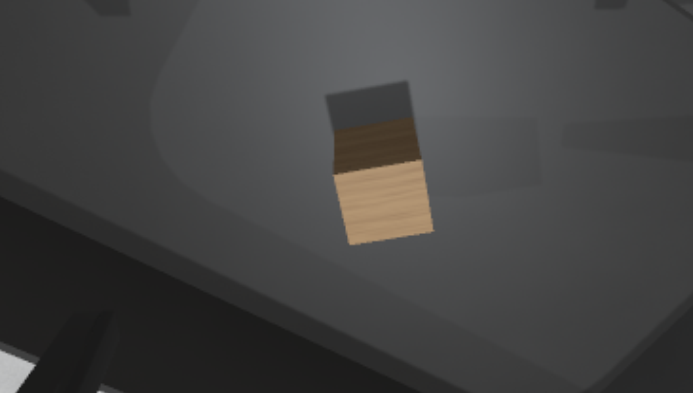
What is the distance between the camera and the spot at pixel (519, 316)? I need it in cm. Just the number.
23

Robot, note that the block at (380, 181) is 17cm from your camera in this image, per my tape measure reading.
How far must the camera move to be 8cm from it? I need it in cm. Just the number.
9

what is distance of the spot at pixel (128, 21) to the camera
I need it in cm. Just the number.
17.4

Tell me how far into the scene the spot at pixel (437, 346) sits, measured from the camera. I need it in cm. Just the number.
23.2

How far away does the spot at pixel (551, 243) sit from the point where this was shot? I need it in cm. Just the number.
21.1

